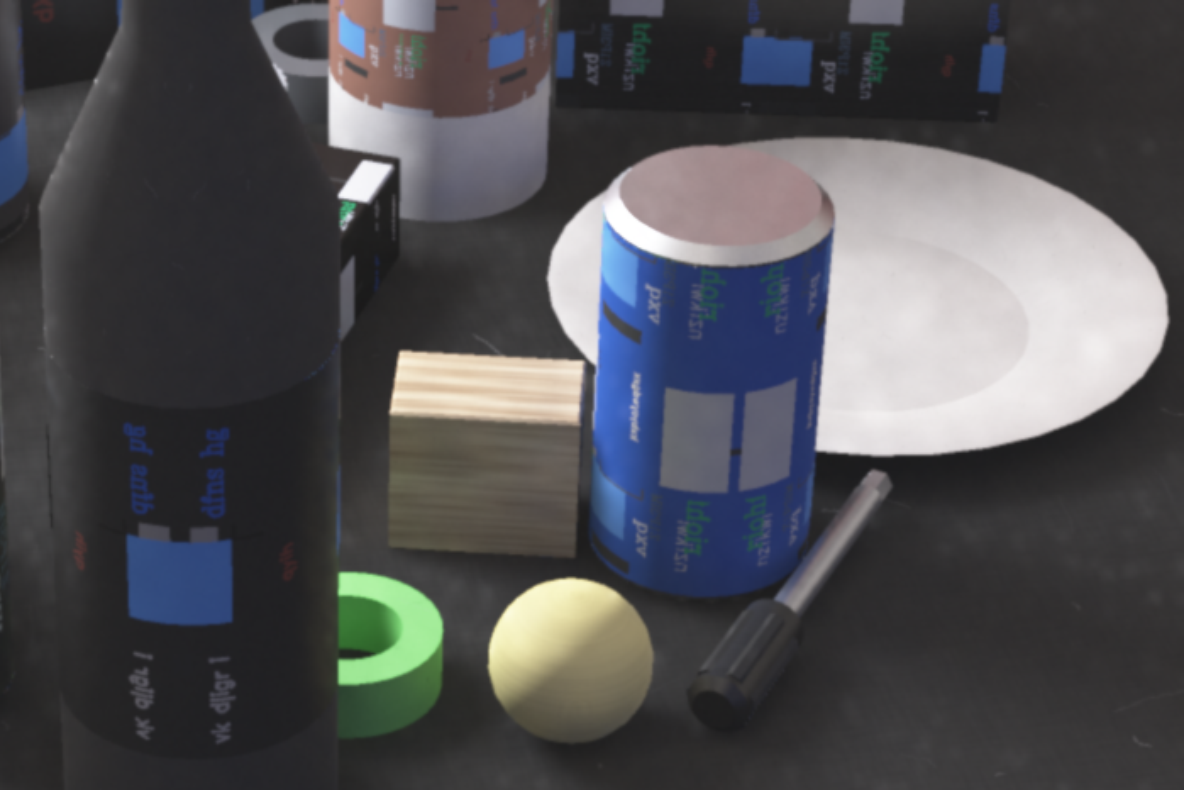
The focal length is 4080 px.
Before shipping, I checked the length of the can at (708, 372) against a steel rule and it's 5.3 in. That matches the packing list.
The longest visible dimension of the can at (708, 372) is 5.3 in.
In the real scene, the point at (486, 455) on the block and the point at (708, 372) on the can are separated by 3.3 in, point to point.
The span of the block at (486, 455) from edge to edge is 2.2 in.
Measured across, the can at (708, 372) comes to 2.6 in.
